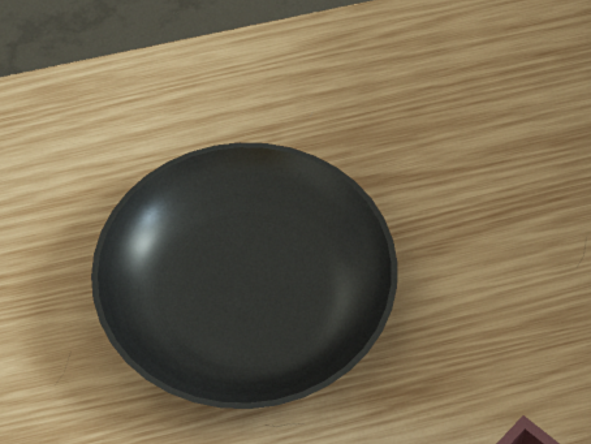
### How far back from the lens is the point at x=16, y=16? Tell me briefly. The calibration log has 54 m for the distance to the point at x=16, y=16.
54 m can't be right. It looks like about 53.7 inches.

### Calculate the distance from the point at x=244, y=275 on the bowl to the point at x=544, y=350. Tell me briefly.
~5.8 inches

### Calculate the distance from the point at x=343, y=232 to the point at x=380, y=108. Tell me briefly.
Approximately 3.3 inches.

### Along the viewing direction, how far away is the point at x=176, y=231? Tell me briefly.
Close to 34.7 inches.

